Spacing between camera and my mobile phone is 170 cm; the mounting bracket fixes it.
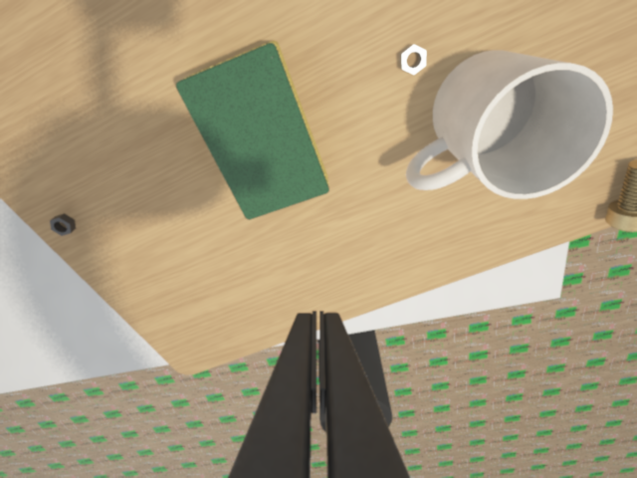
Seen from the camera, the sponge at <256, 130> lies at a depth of 25.6 cm.
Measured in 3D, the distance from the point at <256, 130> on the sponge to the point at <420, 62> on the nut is 12.4 cm.
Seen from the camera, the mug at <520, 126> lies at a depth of 28.4 cm.
